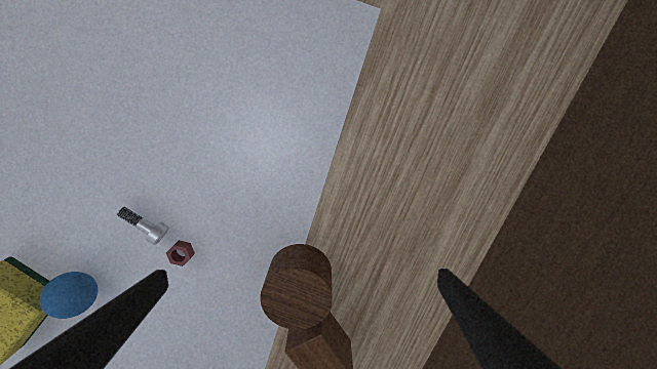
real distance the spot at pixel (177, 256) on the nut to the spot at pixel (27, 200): 14 centimeters.
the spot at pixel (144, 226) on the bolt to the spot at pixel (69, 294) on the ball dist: 9 centimeters.
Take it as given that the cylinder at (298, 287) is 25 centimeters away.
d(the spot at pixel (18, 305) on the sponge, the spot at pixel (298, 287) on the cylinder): 25 centimeters.
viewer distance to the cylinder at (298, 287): 25 centimeters.
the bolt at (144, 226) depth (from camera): 26 centimeters.
